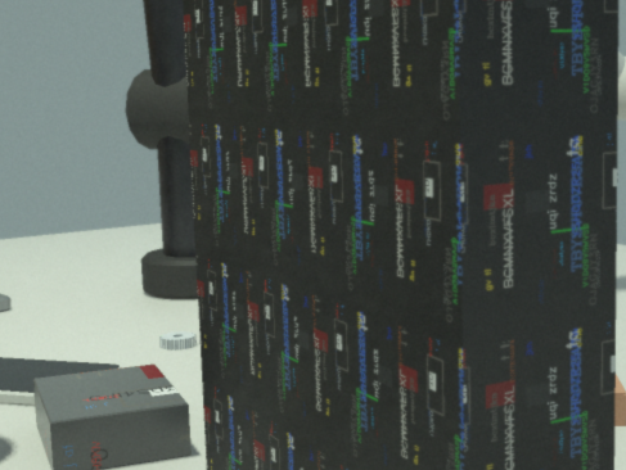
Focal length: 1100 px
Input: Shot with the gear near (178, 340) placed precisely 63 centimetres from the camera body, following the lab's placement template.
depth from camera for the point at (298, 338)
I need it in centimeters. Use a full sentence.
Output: The scene depth at the point at (298, 338) is 33 centimetres.
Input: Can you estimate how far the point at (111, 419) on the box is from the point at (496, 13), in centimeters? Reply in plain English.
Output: Straight-line distance, the point at (111, 419) on the box to the point at (496, 13): 26.2 centimetres.
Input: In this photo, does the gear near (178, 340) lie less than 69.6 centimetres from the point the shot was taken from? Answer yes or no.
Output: yes
